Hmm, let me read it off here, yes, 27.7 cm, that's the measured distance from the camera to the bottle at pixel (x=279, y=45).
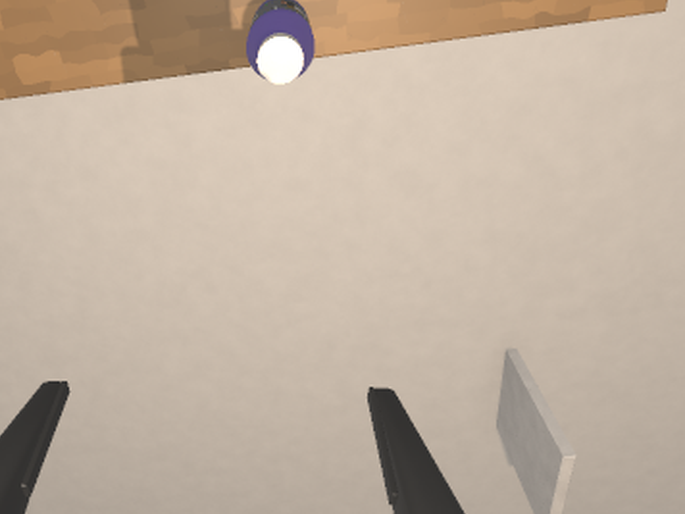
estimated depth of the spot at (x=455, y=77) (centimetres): 108.2
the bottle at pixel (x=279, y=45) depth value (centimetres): 27.7
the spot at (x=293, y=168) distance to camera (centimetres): 114.7
